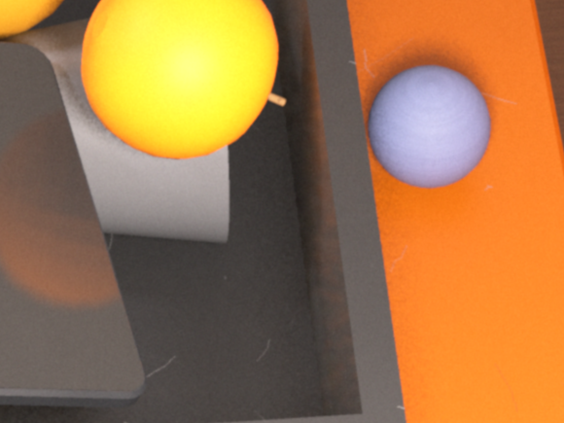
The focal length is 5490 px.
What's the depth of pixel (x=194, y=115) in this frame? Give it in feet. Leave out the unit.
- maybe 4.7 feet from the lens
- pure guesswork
5.8
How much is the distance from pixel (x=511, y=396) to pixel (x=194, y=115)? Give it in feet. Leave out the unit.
0.5
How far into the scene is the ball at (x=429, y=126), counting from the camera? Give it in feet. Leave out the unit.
6.2
